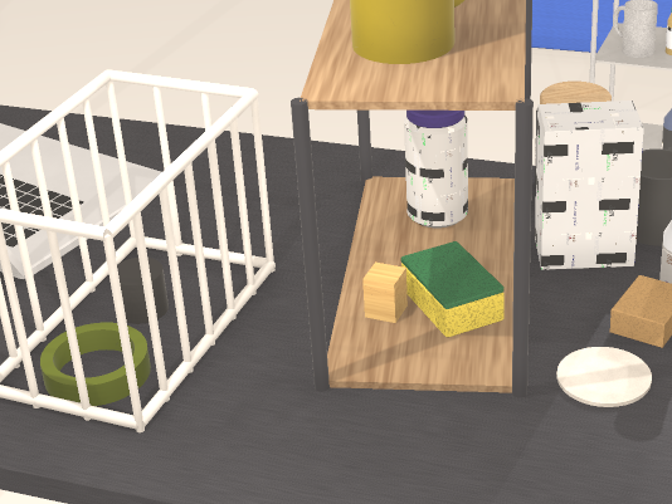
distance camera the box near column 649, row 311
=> around 1.25 m
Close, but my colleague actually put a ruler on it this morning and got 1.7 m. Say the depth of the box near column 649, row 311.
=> 1.7 m
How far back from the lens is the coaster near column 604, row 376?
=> around 1.64 m
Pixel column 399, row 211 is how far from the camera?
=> around 2 m
